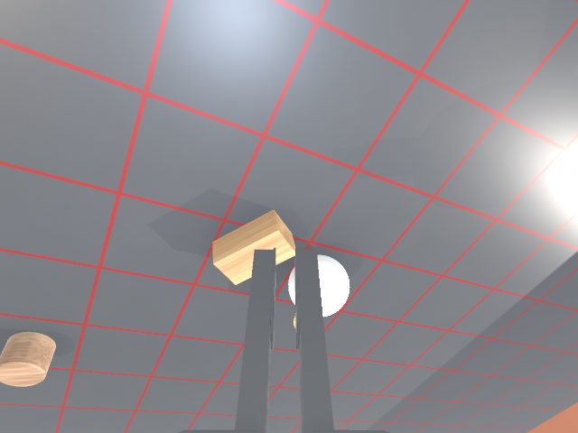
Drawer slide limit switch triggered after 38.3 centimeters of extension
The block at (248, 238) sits 20.5 centimeters from the camera.
